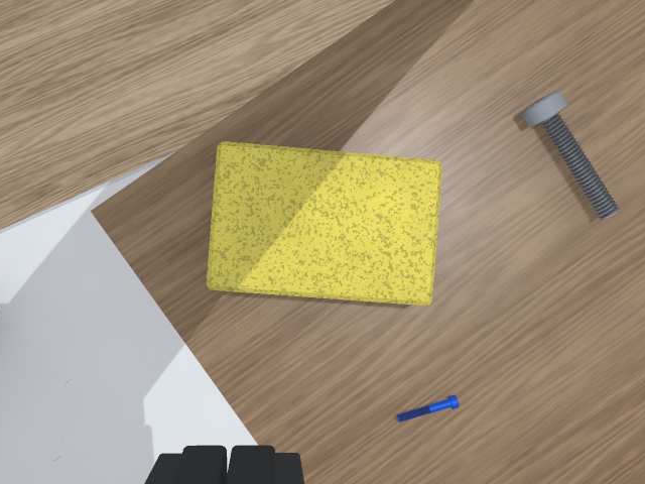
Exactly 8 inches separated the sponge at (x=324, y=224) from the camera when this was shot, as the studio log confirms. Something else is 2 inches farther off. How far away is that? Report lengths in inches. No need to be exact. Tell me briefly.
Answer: It works out to 10 inches.
